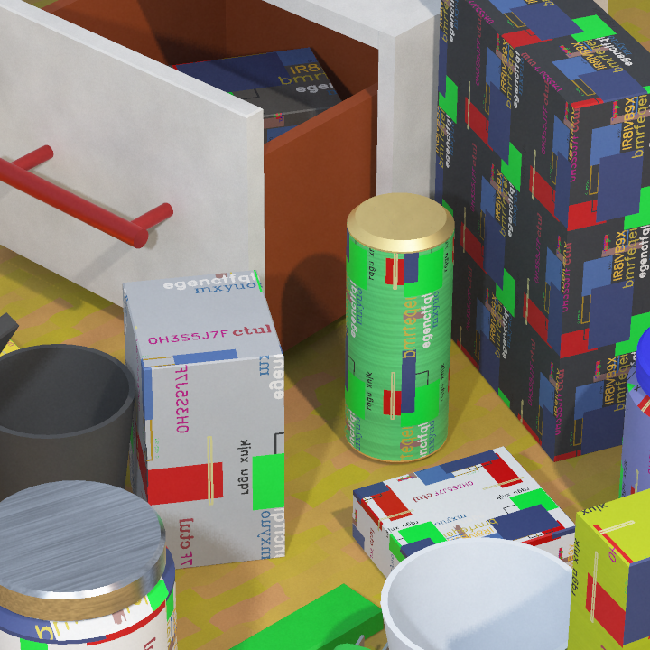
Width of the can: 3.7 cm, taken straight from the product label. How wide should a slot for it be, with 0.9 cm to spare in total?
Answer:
4.6 cm.
